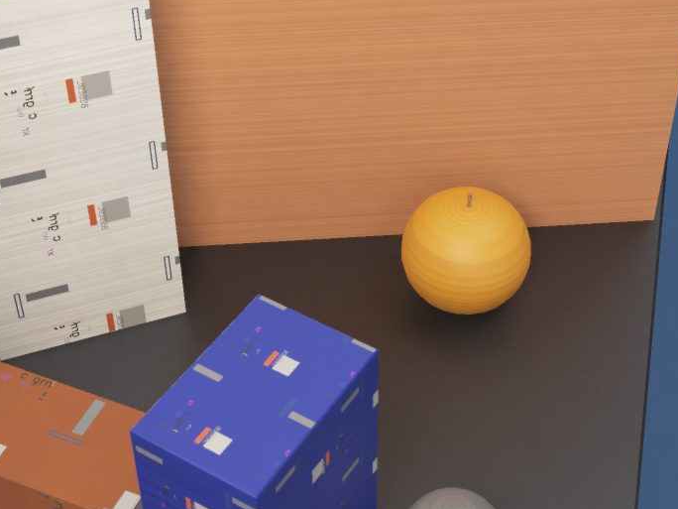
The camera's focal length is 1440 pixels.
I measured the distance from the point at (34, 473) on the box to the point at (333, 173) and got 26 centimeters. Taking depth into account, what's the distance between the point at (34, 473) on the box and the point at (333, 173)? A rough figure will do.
The stated value is 26 centimeters.
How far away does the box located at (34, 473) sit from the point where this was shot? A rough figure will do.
It's 66 centimeters away.
